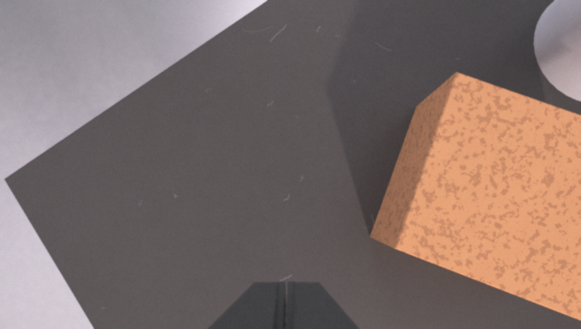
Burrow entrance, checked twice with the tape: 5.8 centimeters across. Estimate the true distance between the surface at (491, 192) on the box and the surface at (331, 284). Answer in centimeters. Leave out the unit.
12.6
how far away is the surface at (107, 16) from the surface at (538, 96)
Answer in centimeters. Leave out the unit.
99.2
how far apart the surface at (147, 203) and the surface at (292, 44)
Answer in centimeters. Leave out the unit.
16.3
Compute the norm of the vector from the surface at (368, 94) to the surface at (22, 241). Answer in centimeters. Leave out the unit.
96
